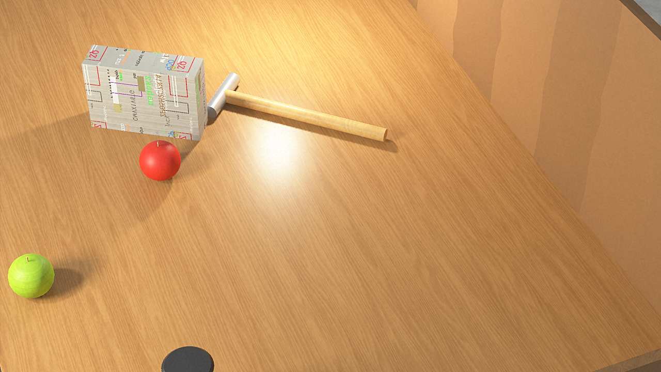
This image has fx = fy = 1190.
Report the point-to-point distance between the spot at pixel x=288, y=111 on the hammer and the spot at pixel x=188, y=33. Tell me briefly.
0.35 m
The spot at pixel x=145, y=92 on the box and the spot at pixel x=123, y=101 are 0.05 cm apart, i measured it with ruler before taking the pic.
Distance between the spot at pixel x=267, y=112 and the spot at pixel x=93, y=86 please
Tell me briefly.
That's roughly 0.32 m.
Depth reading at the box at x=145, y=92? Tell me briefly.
The box at x=145, y=92 sits about 2.13 m away.
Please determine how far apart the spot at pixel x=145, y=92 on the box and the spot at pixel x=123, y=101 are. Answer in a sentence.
Roughly 0.05 m. The 0.05 cm figure must have the wrong number or unit.
